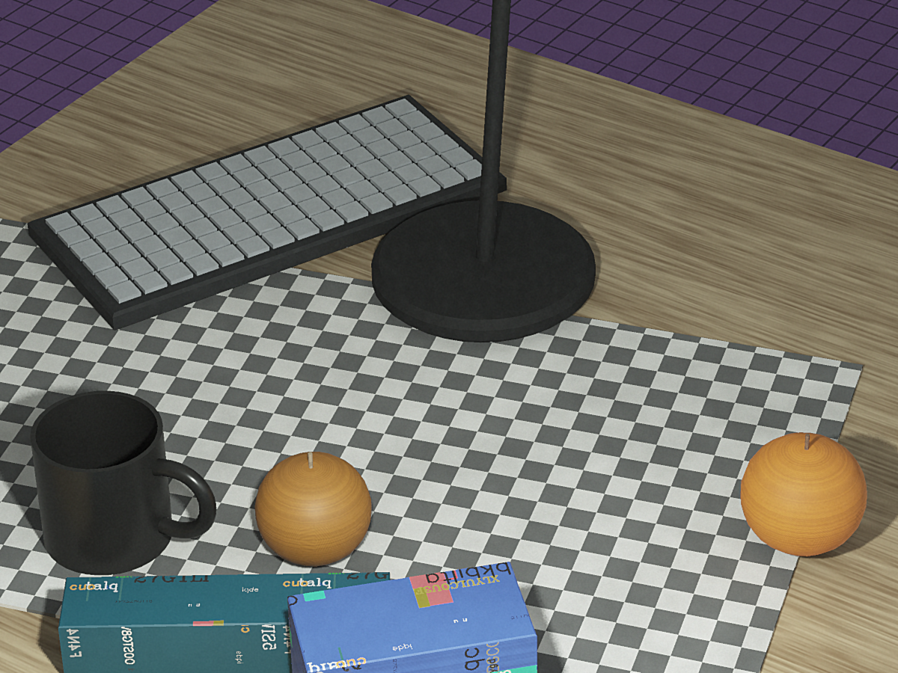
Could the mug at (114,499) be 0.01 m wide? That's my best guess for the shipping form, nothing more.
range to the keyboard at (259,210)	1.97 m
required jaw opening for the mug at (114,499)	0.08 m
